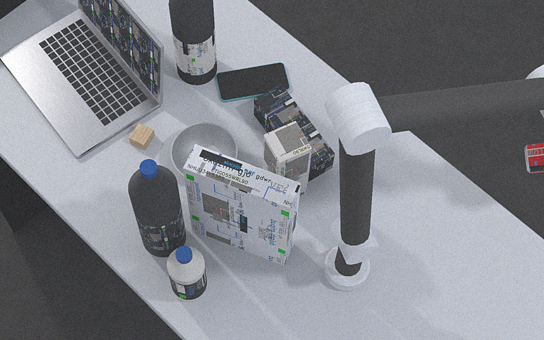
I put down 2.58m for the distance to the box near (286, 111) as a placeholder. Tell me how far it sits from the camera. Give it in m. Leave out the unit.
1.84
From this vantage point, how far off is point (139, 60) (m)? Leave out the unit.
1.86
